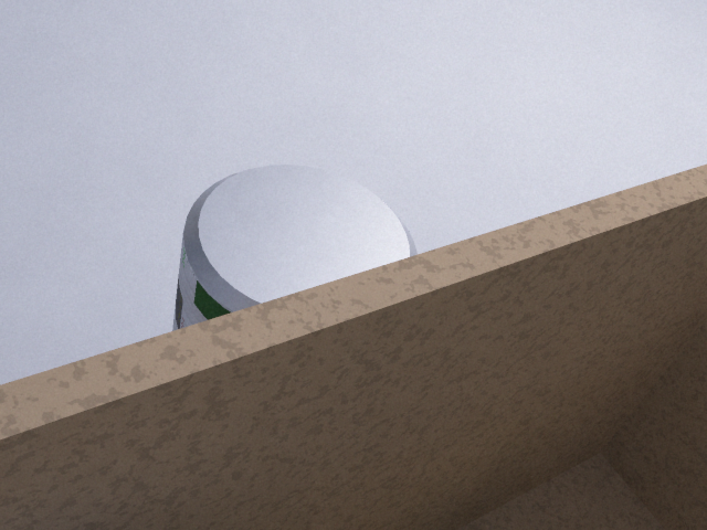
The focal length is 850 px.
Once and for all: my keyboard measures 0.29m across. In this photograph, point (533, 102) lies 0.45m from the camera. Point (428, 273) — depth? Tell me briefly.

Depth: 0.141m.

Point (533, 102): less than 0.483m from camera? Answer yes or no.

yes

